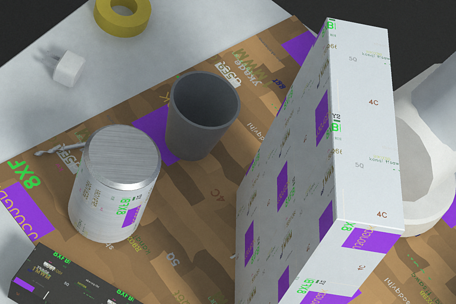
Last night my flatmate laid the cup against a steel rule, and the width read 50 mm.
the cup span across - 50 mm.
